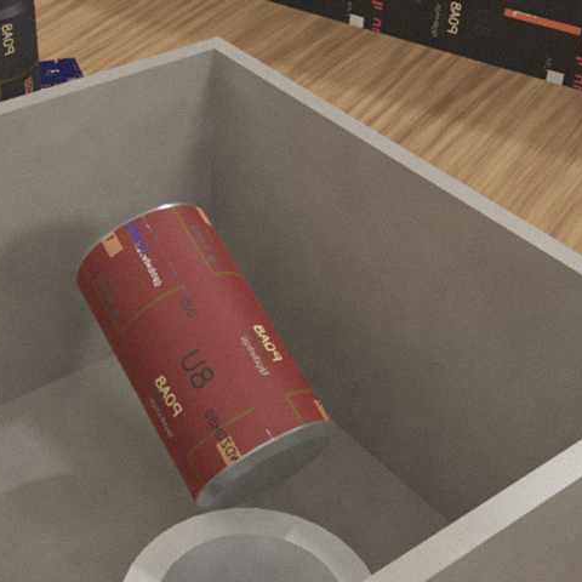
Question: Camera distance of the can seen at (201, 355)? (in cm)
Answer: About 45.6 cm

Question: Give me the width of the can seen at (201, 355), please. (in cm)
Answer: About 6.4 cm

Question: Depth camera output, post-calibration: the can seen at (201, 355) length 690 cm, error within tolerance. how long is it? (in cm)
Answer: It looks closer to 13.2 cm, so I'd double-check that 690 cm.

